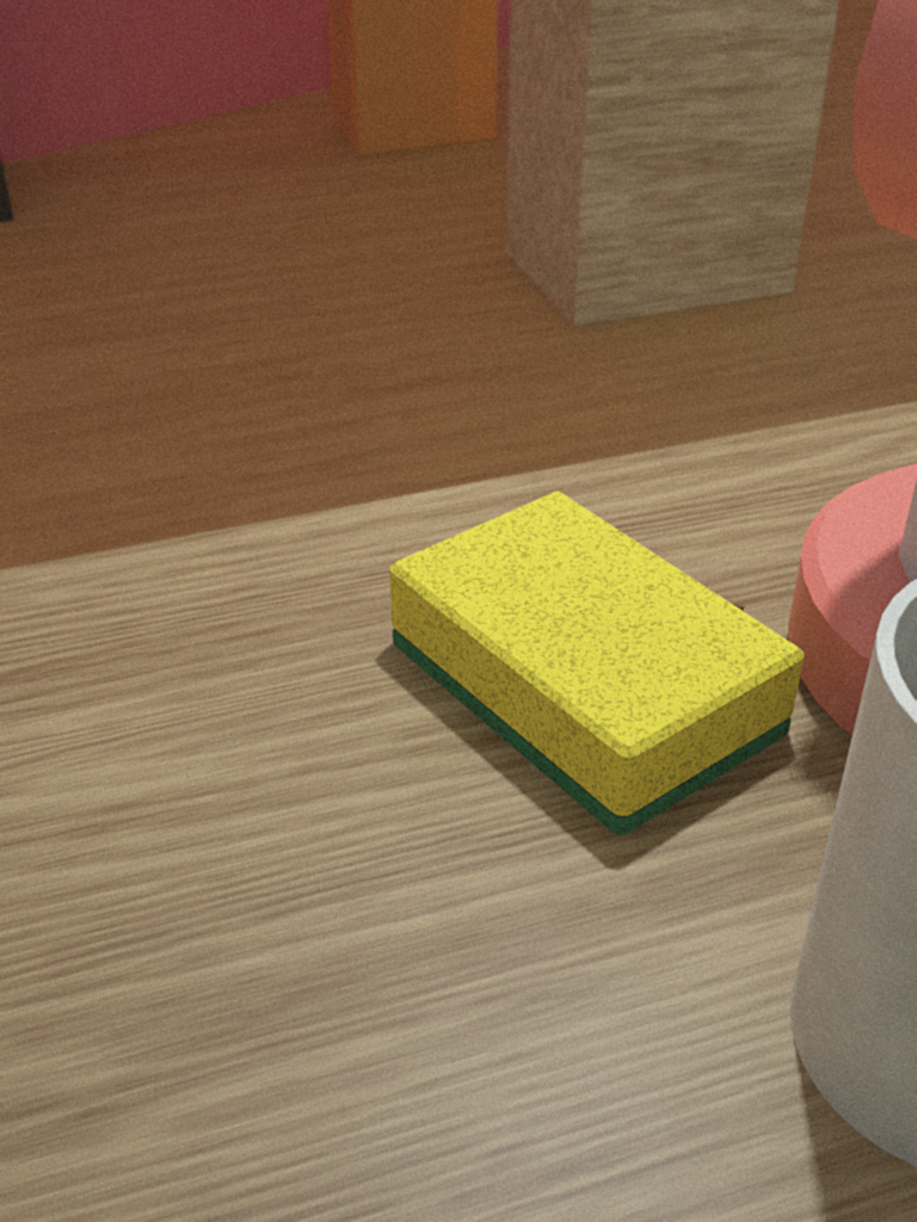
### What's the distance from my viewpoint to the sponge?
About 36.9 centimetres.

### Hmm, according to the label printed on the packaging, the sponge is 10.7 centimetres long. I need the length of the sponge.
10.7 centimetres.

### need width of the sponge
About 7.2 centimetres.

